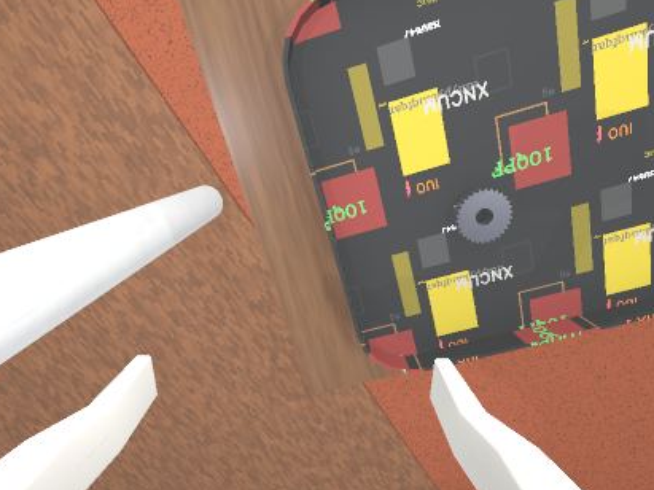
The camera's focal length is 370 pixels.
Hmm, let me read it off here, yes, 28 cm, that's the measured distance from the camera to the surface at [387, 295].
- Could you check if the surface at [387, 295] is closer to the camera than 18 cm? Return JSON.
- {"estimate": false}
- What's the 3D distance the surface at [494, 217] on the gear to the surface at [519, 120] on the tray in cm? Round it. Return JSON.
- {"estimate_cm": 6}
